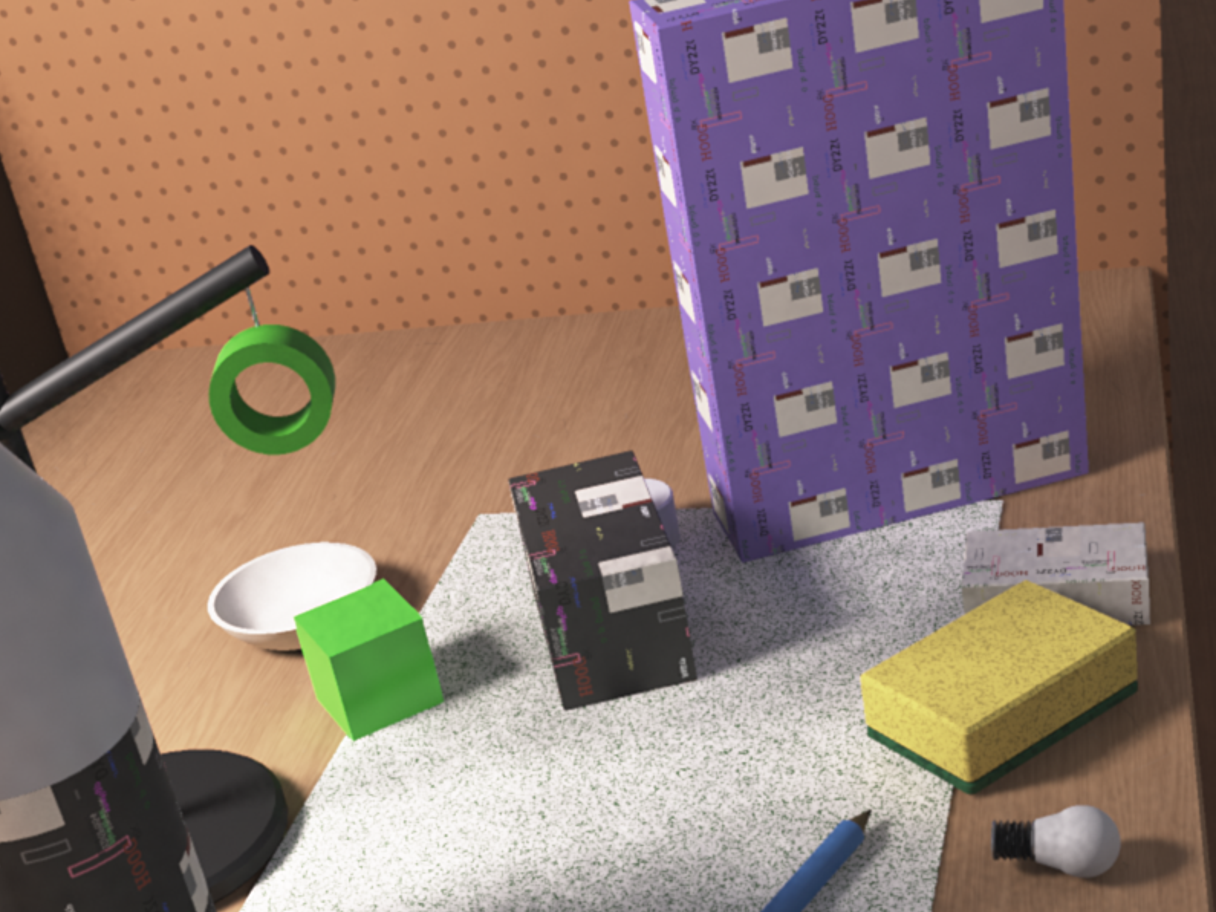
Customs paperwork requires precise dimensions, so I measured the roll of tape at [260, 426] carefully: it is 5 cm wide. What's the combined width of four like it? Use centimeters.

That comes to 20 cm.

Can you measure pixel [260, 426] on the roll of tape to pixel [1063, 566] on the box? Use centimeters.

40 cm

